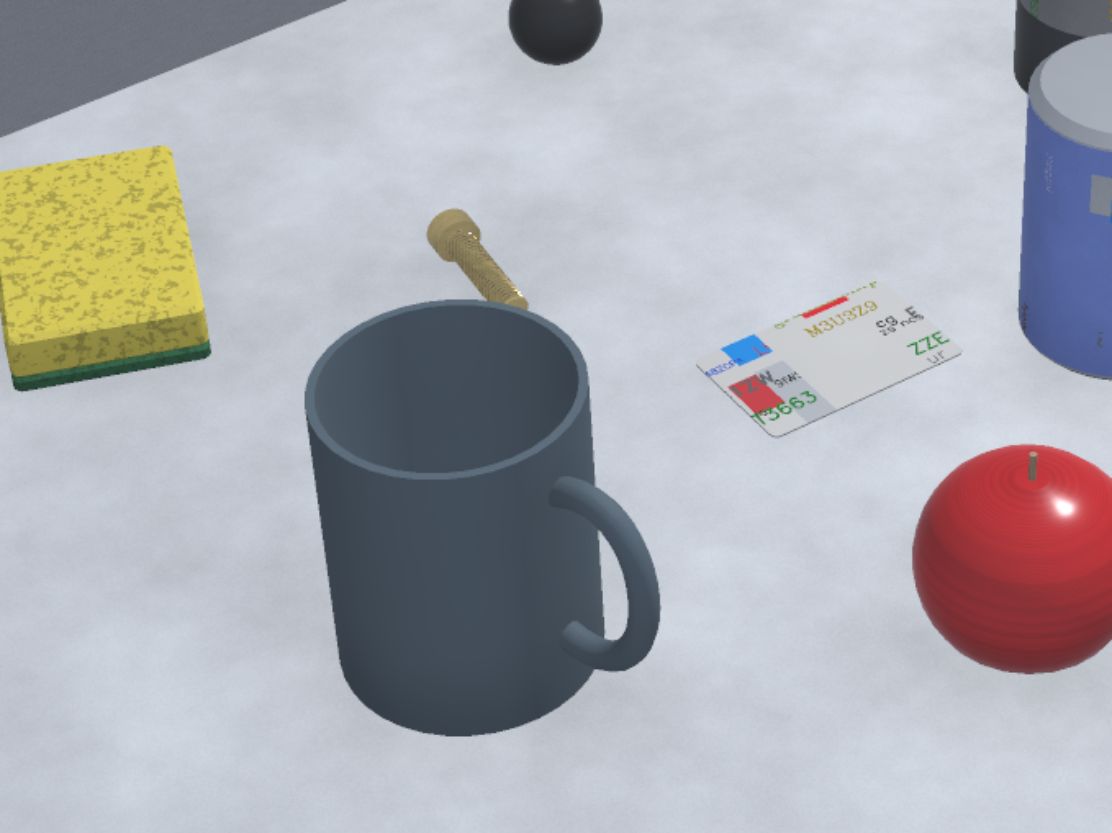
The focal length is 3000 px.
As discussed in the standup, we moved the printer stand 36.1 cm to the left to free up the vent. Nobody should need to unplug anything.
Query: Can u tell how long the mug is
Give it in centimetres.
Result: 13.8 cm
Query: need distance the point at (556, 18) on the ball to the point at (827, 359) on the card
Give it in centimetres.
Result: 22.1 cm
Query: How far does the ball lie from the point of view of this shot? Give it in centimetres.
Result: 124.6 cm
